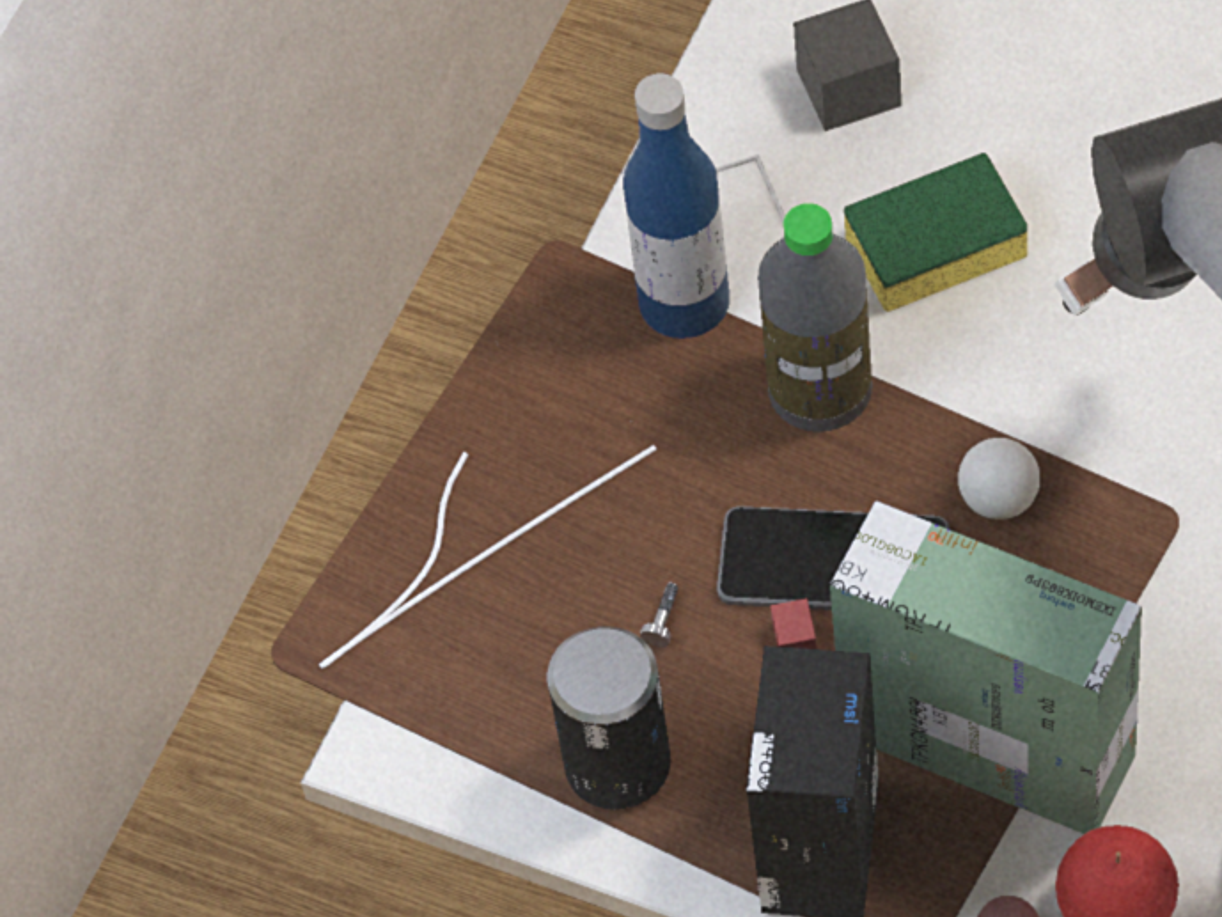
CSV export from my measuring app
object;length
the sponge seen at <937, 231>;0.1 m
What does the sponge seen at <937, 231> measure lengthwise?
0.1 m
